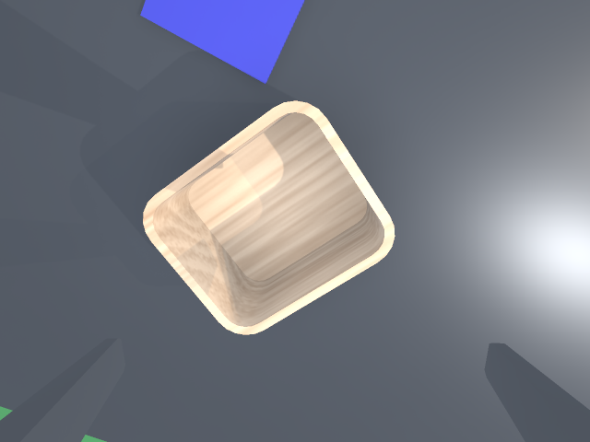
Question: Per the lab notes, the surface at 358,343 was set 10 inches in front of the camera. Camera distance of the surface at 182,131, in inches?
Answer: 8.5 inches.

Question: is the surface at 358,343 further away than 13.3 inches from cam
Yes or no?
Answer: No.

